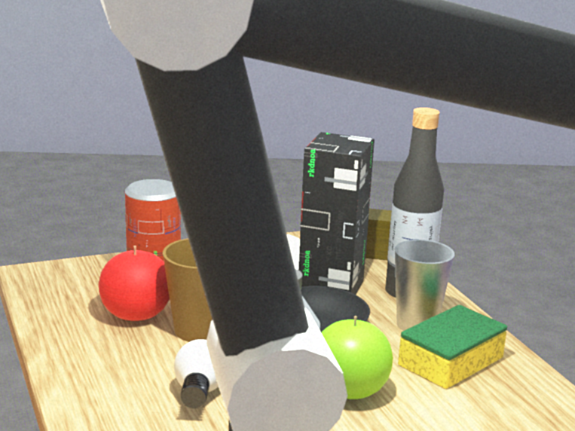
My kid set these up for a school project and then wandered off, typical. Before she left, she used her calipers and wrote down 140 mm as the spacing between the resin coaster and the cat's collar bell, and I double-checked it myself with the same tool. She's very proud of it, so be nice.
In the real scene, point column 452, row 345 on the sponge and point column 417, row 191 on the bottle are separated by 211 mm, point to point.
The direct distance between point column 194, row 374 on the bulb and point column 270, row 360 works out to 318 mm.
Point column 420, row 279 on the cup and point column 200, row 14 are 599 mm apart.
